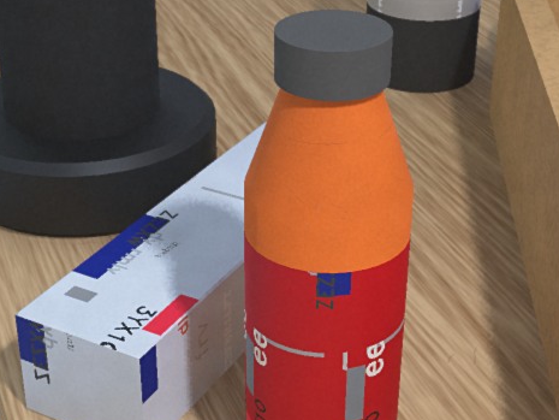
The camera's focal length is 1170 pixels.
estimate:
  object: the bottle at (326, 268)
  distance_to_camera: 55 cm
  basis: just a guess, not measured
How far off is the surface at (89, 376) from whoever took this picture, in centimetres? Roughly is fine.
37 cm.
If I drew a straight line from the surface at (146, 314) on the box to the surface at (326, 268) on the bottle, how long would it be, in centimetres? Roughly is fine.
9 cm.
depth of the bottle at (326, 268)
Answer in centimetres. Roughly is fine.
30 cm.
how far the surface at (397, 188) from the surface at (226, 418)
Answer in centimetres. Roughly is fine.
12 cm.
